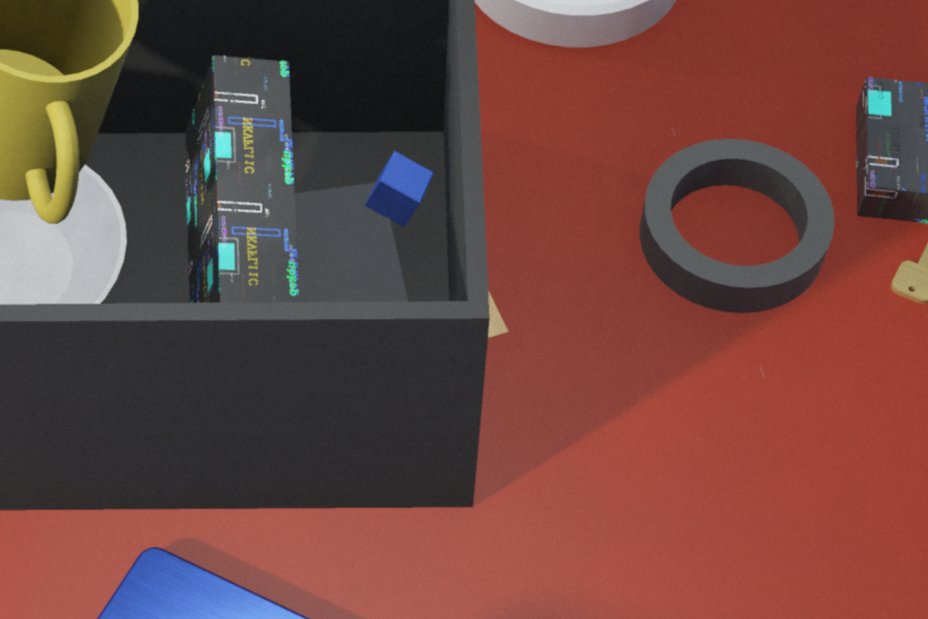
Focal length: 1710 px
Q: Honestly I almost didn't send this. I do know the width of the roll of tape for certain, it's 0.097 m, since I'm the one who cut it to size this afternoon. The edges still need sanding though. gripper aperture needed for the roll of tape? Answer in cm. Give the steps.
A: Physical size = 9.7 cm, as given
There's nothing to calculate: the width is 9.7 cm.
